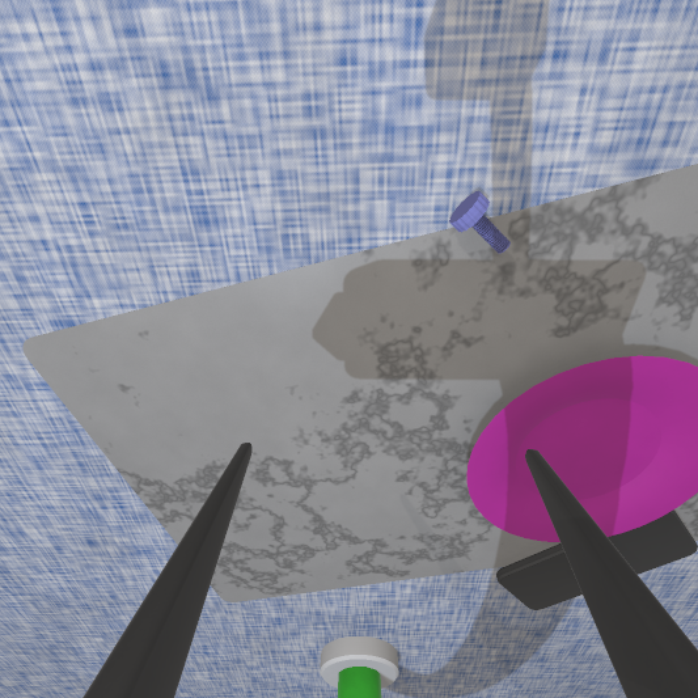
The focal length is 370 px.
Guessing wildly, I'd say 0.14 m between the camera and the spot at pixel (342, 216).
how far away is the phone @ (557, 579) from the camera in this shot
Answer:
0.333 m.
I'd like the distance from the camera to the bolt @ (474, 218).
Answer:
0.175 m.
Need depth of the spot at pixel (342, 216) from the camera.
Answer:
0.194 m.
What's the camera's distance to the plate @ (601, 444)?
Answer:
0.259 m.
